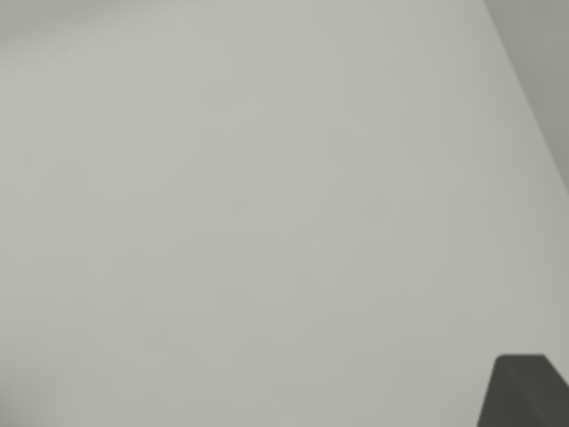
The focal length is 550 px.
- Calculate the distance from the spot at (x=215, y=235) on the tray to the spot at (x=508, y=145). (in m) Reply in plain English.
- Straight-line distance, the spot at (x=215, y=235) on the tray to the spot at (x=508, y=145): 0.077 m.
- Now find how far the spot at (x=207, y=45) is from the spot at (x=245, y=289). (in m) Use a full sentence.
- The segment joining the spot at (x=245, y=289) and the spot at (x=207, y=45) has a length of 0.059 m.
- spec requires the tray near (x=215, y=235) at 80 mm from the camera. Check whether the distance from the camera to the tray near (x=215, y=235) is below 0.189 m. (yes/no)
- yes
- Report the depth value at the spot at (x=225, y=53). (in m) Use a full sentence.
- The distance from the camera to the spot at (x=225, y=53) is 0.135 m.
